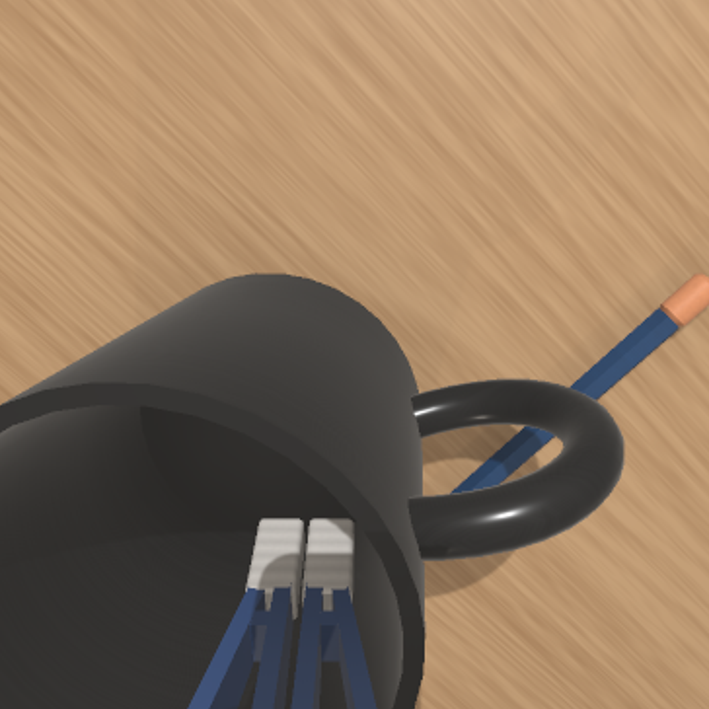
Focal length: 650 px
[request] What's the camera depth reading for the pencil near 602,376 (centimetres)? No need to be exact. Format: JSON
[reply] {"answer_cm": 16}
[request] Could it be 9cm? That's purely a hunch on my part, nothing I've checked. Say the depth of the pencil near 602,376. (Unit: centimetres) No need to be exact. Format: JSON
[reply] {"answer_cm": 16}
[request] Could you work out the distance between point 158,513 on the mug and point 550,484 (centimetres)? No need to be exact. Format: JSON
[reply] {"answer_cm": 11}
